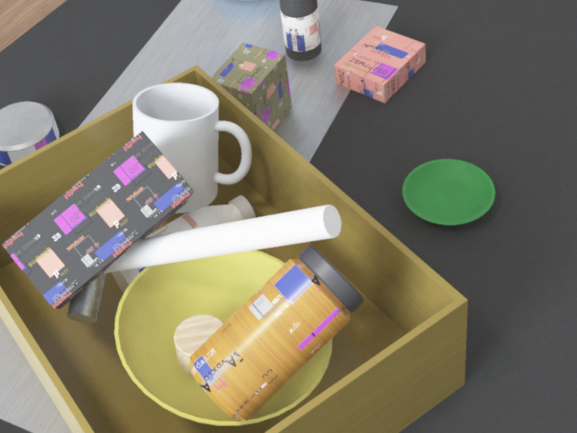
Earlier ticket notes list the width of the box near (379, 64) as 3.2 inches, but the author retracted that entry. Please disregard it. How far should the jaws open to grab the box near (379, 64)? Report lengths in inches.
3.6

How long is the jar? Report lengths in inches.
5.3

